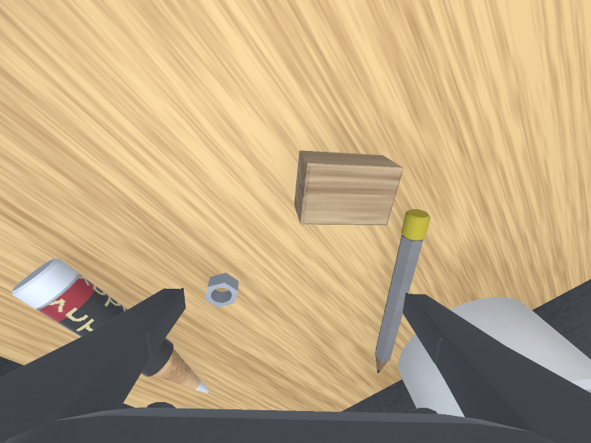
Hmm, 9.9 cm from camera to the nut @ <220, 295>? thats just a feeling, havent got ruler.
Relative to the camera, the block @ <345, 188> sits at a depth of 8.5 cm.
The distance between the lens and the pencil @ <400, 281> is 12.3 cm.
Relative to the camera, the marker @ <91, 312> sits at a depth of 10.1 cm.
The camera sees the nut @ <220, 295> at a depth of 12 cm.
